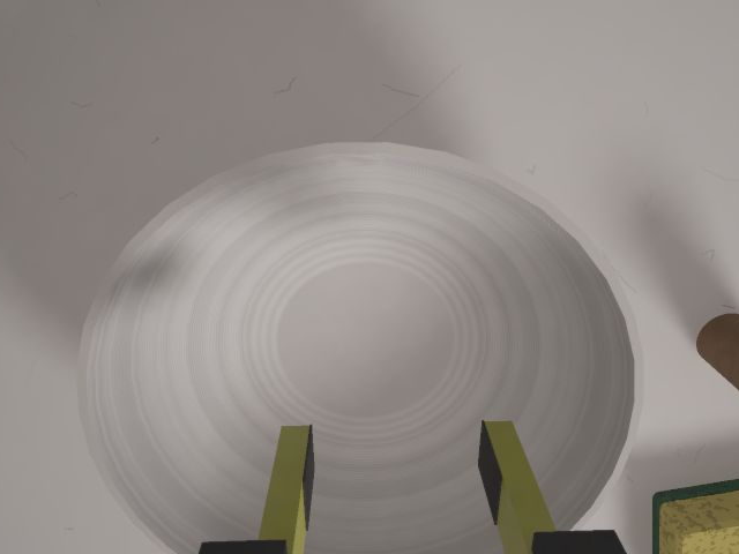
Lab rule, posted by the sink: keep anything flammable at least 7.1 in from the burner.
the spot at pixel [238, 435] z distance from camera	9 in
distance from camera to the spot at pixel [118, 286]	6.4 in
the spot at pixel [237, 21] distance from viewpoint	7.2 in
